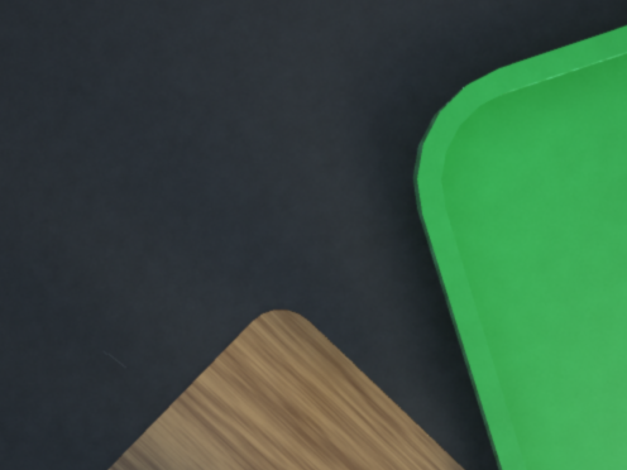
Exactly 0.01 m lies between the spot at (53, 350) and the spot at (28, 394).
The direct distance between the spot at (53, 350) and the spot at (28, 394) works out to 0.01 m.
